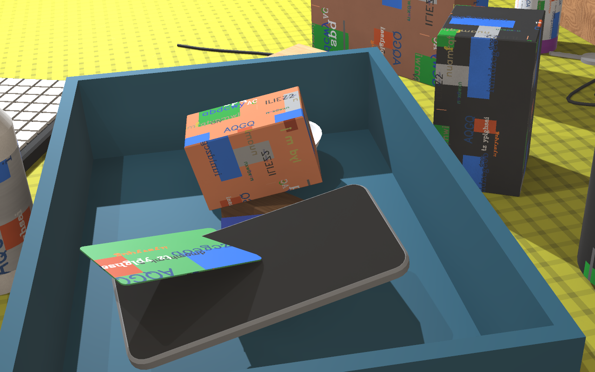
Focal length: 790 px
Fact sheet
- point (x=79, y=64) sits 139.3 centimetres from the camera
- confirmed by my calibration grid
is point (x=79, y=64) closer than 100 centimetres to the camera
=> no
